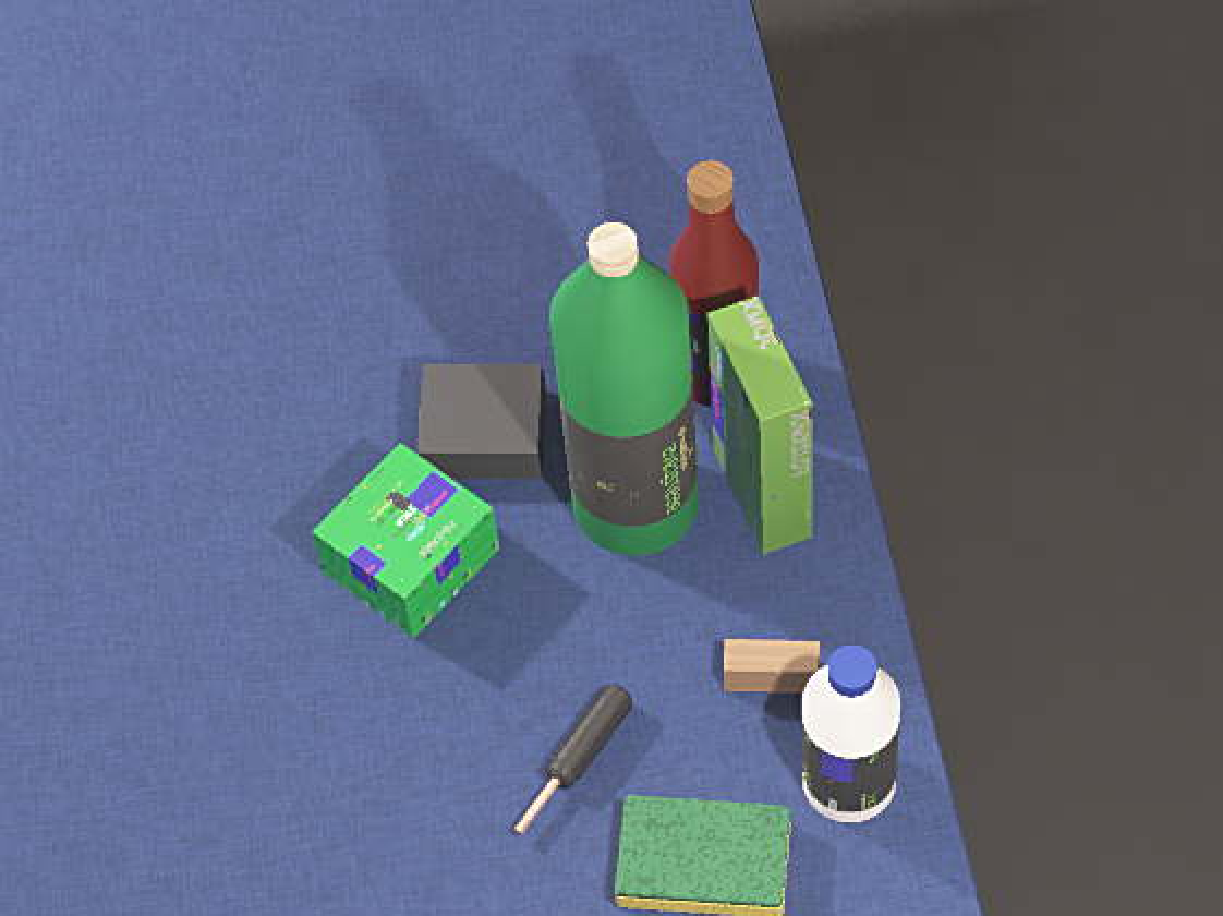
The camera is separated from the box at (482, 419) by 7.4 ft.
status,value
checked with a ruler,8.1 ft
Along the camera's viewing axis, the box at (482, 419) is 8.1 ft out.
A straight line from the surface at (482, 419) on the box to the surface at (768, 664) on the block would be 1 ft long.
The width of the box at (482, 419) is 0.3 ft.
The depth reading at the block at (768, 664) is 7.7 ft.
